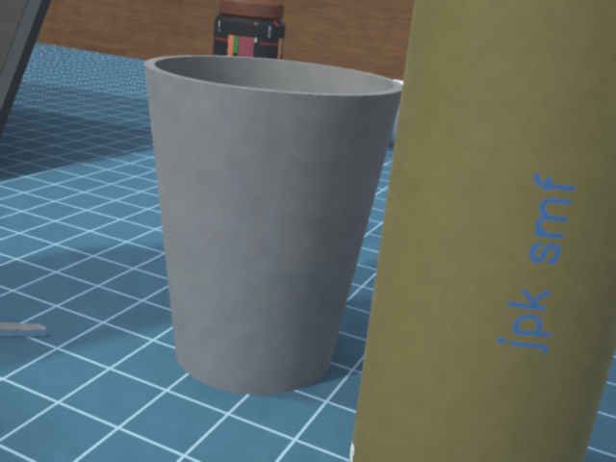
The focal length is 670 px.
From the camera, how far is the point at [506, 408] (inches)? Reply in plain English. The distance between the lens and the point at [506, 408] is 5.1 inches.
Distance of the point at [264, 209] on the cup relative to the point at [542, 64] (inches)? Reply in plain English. The direct distance between the point at [264, 209] on the cup and the point at [542, 64] works out to 3.8 inches.
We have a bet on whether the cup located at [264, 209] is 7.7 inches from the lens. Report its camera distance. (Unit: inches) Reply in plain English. The distance between the lens and the cup located at [264, 209] is 7.5 inches.
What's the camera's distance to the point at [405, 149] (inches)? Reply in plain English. The range from the camera to the point at [405, 149] is 5.2 inches.
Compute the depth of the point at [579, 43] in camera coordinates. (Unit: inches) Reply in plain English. The distance between the lens and the point at [579, 43] is 4.2 inches.
